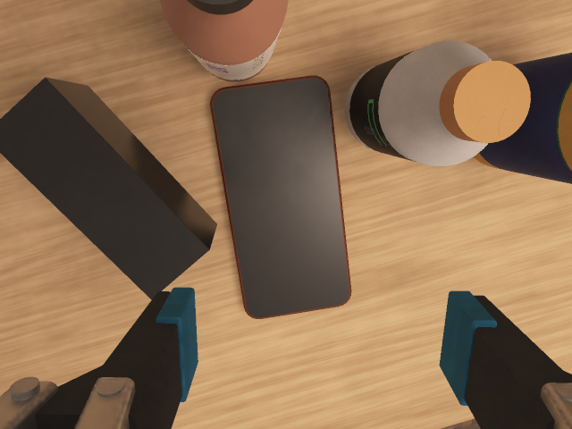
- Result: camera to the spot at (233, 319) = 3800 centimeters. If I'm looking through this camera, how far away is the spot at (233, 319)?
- About 31.6 centimeters, going by the photo. Is 3800 centimeters a typo?
